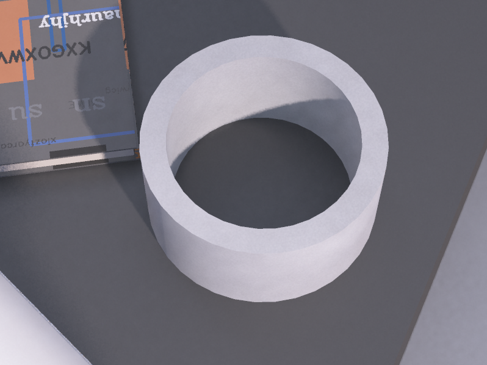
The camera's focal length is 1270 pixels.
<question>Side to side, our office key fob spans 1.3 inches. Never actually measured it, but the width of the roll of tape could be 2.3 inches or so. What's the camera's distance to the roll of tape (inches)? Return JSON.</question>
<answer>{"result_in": 20.9}</answer>
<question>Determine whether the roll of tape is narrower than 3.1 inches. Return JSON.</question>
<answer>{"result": false}</answer>
